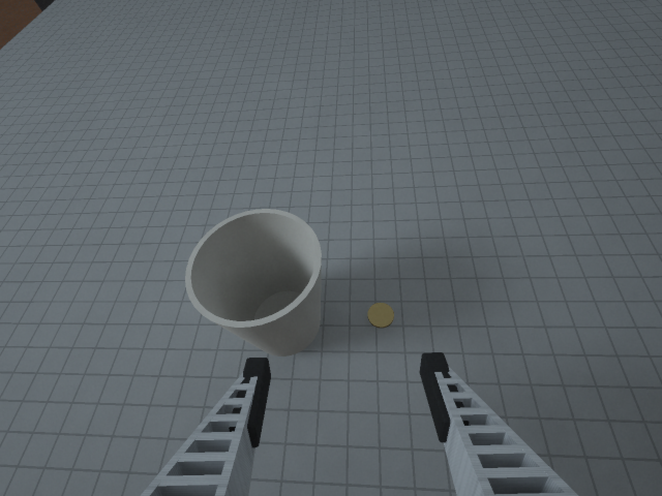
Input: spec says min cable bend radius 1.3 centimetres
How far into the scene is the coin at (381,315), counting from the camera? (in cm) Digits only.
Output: 23.8
